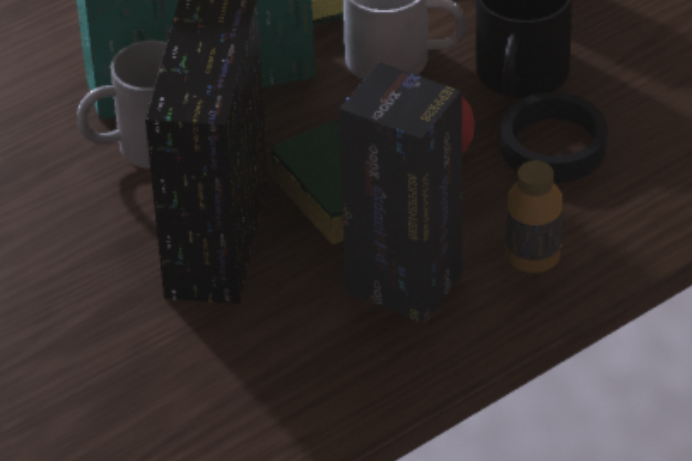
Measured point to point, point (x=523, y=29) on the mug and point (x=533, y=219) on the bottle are 0.23m apart.
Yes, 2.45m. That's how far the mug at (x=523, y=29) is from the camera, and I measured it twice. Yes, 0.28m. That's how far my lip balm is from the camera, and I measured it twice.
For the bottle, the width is 0.04m.
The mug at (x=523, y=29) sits 2.45m from the camera.
